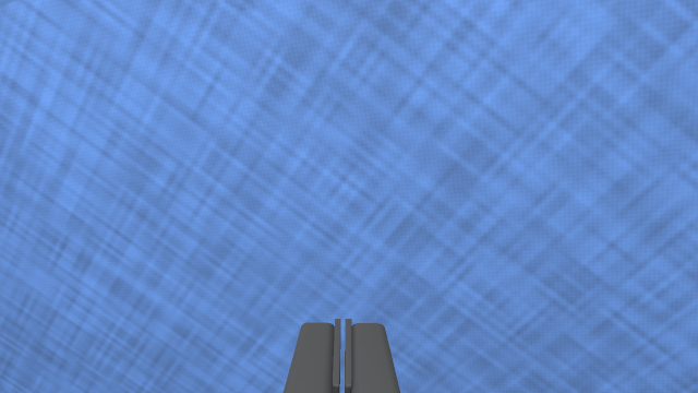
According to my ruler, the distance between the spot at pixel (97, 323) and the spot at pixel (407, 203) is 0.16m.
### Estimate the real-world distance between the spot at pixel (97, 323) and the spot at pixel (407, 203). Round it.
0.16m

